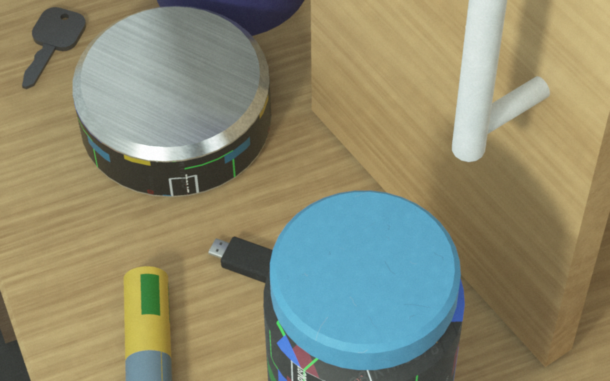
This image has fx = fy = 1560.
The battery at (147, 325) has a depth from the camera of 62 cm.
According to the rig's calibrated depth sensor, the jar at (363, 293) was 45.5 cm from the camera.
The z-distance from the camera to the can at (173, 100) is 62.3 cm.
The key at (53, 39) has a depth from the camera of 68 cm.
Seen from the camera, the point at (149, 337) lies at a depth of 58 cm.
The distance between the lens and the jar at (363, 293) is 45.5 cm.
